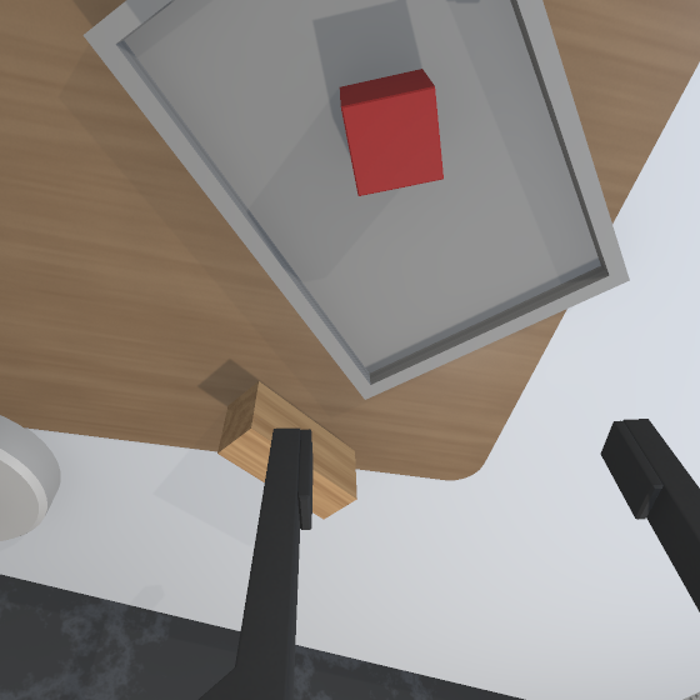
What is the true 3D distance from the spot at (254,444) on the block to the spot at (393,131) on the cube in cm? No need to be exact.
14

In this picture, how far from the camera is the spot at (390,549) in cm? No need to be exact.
35

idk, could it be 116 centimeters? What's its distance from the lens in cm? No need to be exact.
35

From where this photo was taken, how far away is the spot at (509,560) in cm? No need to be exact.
36

